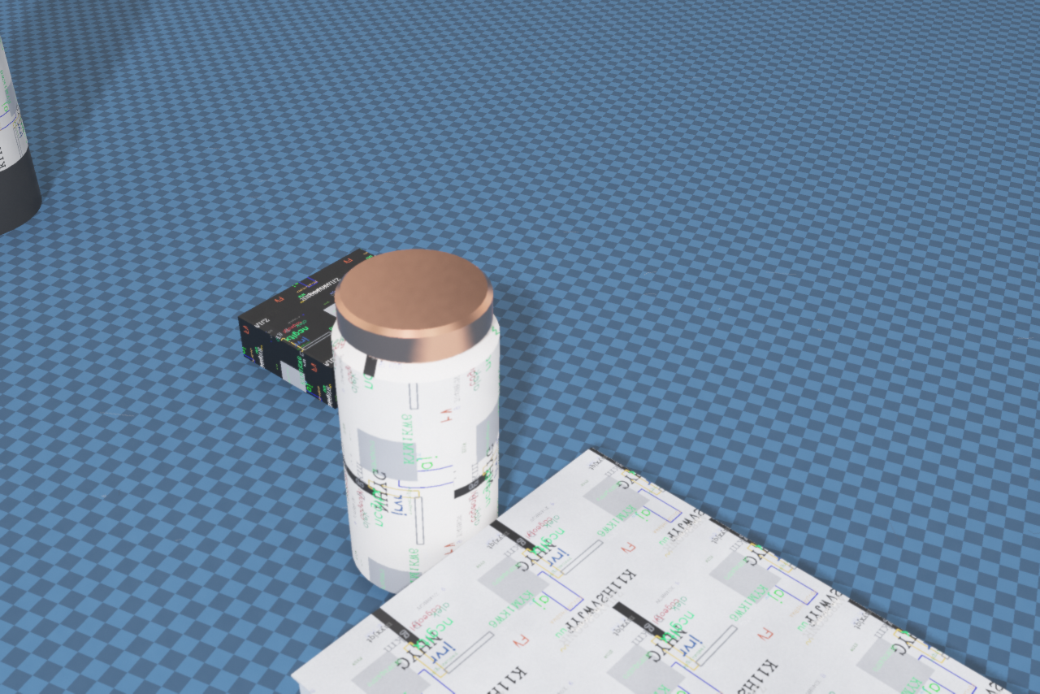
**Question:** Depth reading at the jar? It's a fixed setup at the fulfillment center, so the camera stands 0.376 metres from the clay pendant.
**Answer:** ~0.418 metres.

